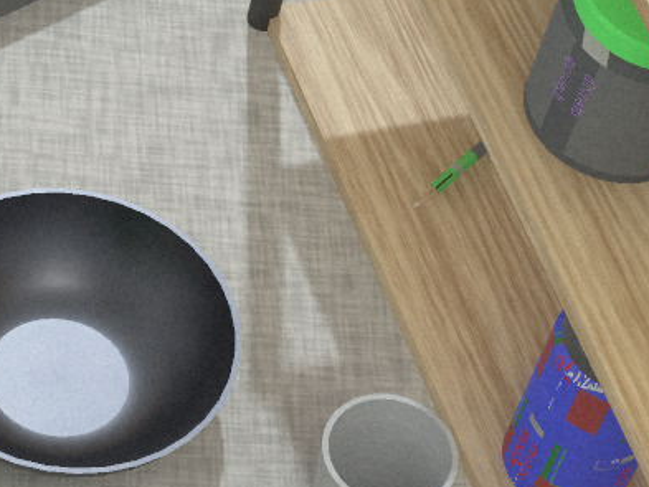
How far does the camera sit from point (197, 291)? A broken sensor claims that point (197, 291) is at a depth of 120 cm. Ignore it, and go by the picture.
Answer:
Approximately 148 cm.
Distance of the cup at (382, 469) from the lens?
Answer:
The camera is 141 cm from the cup at (382, 469).
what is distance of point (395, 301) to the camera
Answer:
It's about 153 cm away.
